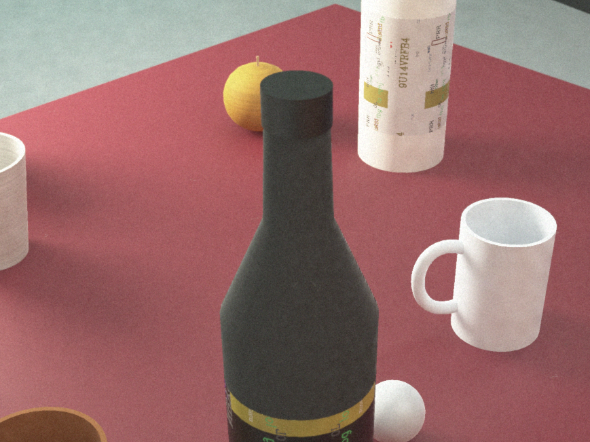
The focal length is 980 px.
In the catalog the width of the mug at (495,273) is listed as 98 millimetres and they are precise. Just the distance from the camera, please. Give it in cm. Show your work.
Real span: about 9.8 cm (given)
Opposite edges: (416, 260), (547, 282)
Span in the image = sqrt((547 - 416)^2 + (282 - 260)^2) = 133 px
Depth = focal length * real span / span in the image = 980 * 9.8 / 133 = 72.2 cm
